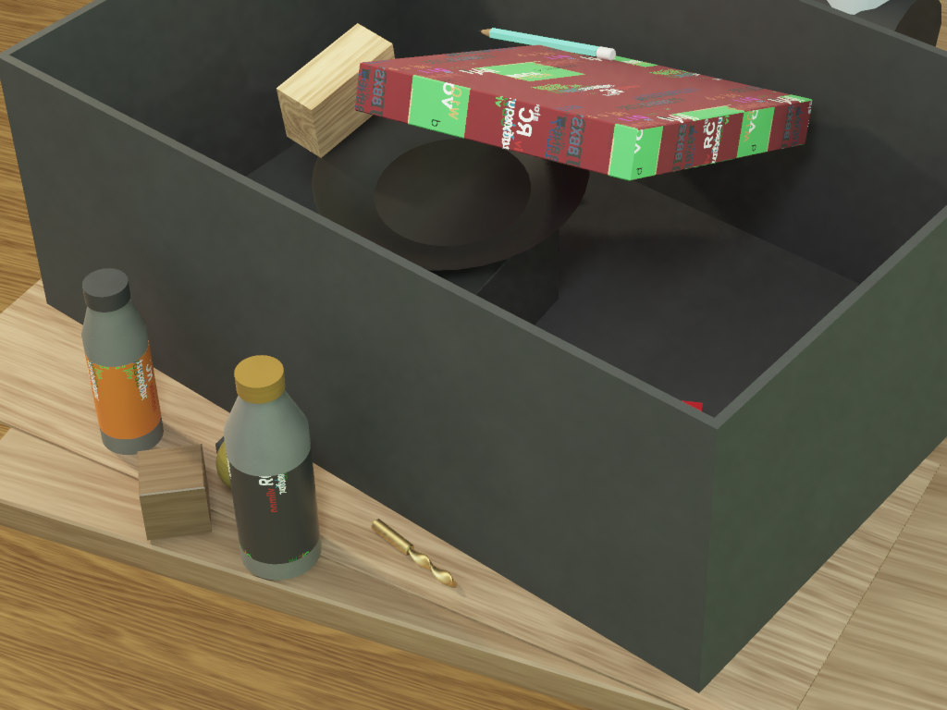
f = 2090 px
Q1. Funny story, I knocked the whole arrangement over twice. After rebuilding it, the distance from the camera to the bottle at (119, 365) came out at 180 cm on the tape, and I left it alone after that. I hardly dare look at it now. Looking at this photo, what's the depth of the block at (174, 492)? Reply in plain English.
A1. Depth: 175 cm.

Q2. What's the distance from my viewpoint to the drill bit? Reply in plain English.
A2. That's 176 cm.

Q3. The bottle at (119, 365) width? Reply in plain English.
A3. 5 cm

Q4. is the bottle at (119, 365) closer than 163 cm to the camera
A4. No

